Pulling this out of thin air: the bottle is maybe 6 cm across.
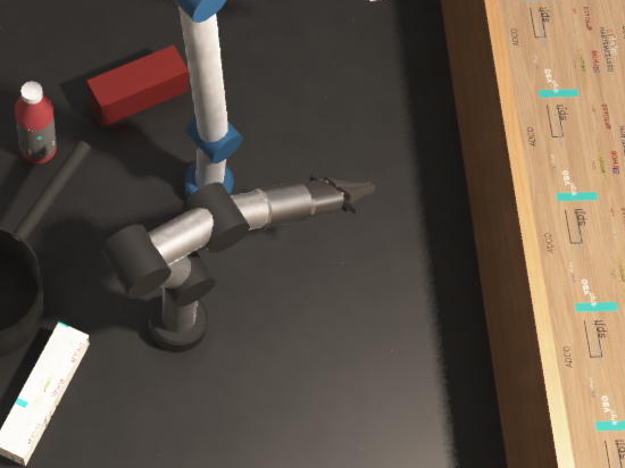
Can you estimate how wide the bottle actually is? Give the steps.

Depth: about 225.6 cm
Edge pixels: (17, 124), (53, 120)
Apparent size = sqrt((53 - 17)^2 + (124 - 120)^2) = 36 px
Focal length: about 1550 px
Real size = depth * apparent size / focal length = 225.6 * 36 / 1550 = 5.2 cm
